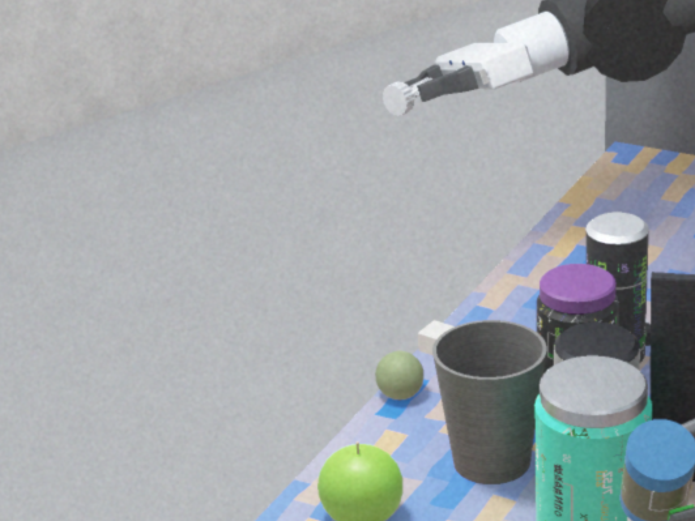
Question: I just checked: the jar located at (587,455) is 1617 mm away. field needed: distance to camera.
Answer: 1617 mm, going by the figure you gave.

